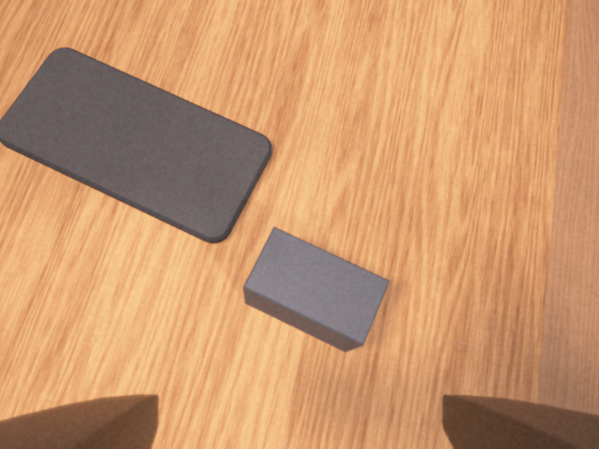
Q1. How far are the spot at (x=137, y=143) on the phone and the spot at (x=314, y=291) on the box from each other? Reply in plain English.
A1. My estimate is 14.5 cm.

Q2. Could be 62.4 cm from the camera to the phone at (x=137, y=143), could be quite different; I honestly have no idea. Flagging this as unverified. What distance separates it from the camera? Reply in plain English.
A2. I'd estimate 29.8 cm.

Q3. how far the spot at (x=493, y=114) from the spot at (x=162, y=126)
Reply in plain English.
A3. Roughly 21.2 cm in a straight line.

